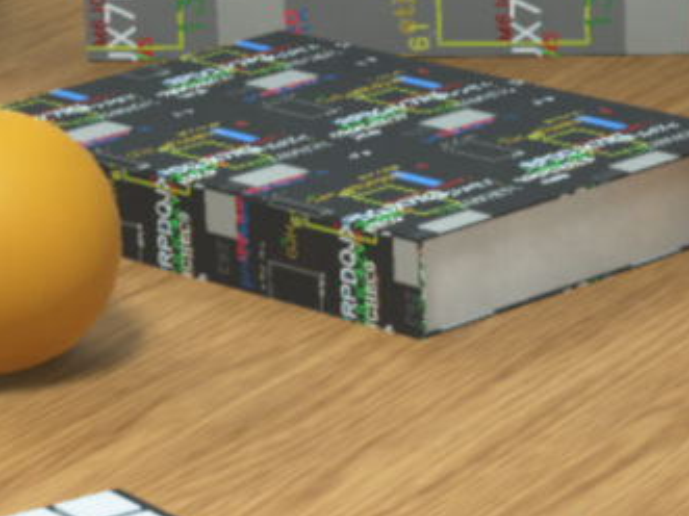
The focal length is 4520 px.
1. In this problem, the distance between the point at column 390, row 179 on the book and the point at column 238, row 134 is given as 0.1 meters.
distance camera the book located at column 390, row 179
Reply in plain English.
The depth is 1.79 meters.
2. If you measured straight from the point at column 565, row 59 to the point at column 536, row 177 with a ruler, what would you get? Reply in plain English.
I get 0.35 meters.
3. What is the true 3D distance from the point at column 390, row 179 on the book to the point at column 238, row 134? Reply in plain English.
It's 0.1 meters.
